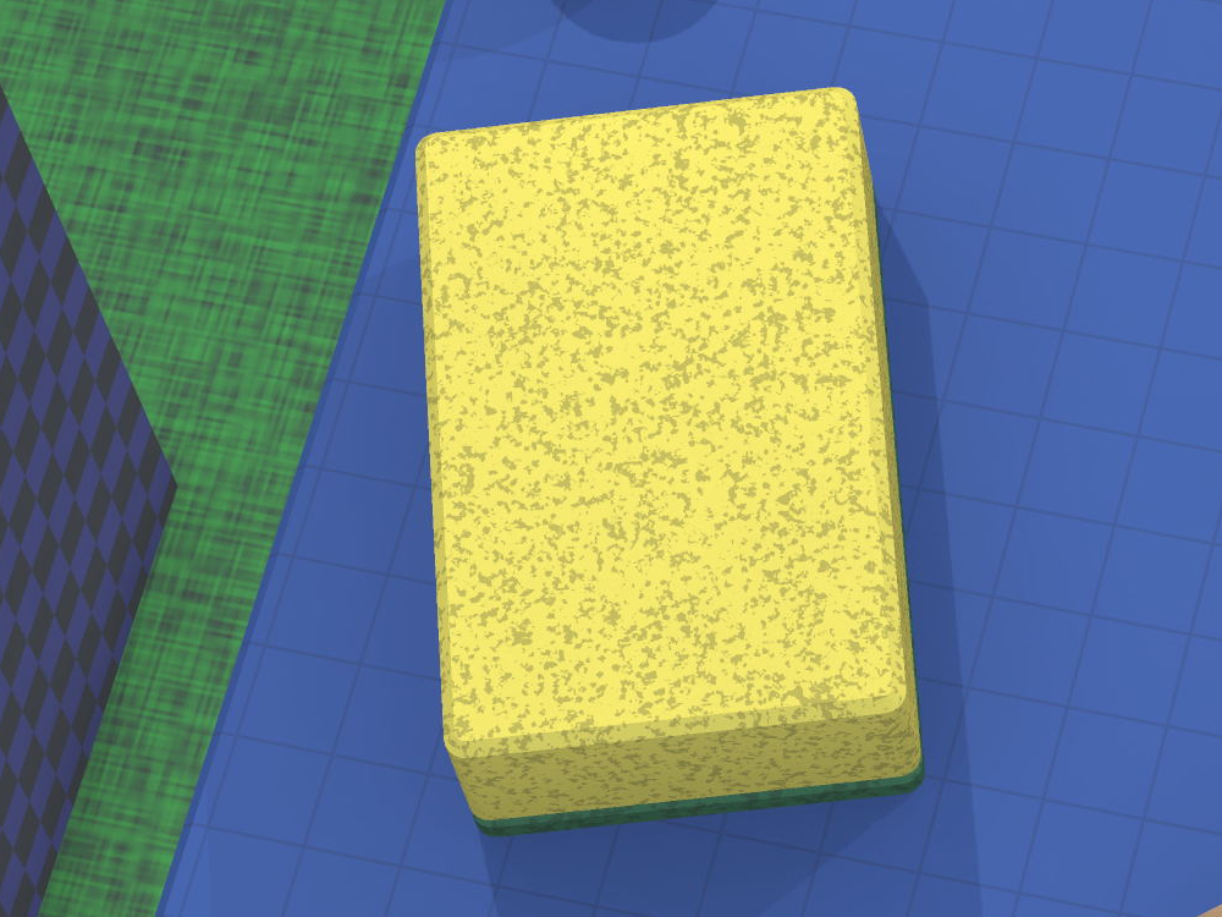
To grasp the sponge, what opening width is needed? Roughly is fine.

7 cm

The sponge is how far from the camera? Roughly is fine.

104 cm

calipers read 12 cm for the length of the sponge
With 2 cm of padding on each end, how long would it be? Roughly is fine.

16 cm

